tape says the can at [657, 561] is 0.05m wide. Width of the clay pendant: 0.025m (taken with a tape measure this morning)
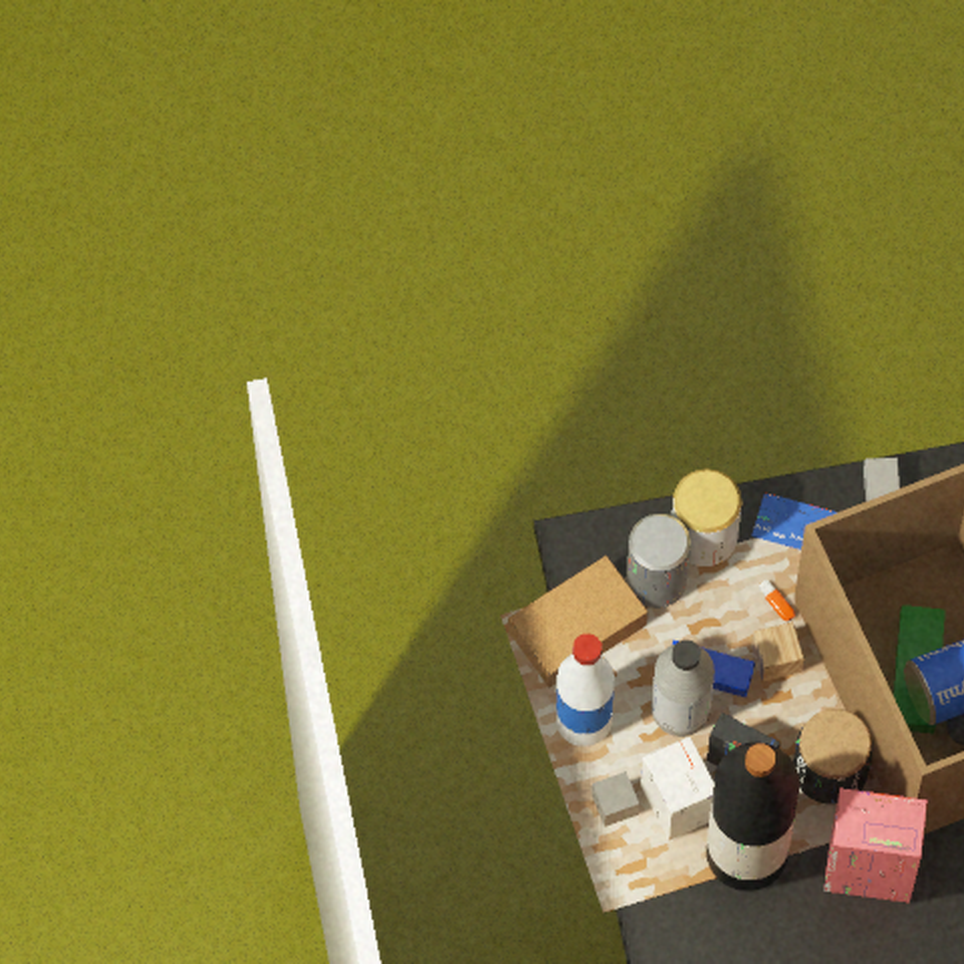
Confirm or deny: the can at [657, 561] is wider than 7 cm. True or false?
False.
